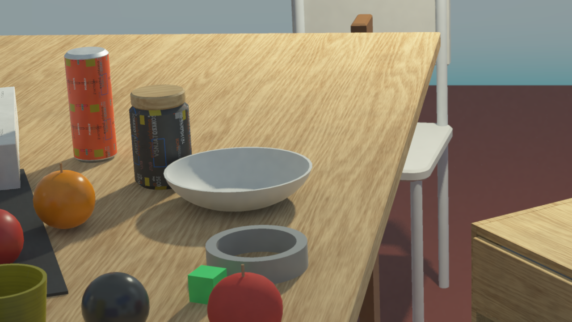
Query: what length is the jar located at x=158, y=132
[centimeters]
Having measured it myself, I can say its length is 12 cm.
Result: 12 cm
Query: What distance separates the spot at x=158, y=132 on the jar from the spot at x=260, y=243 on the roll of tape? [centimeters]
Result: 23.9 cm
